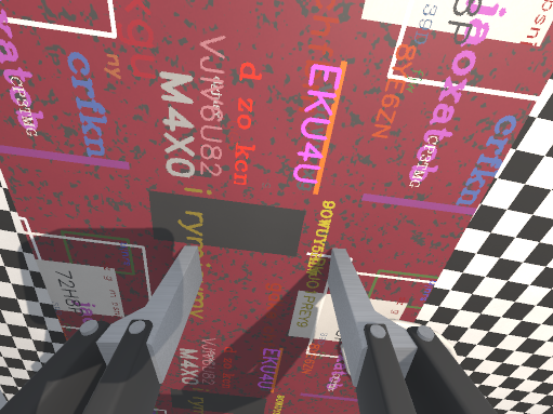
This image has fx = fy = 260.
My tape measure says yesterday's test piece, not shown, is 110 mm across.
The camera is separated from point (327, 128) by 99 mm.
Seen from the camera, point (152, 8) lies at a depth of 84 mm.
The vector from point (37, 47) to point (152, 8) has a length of 44 mm.
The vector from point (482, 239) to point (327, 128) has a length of 93 mm.
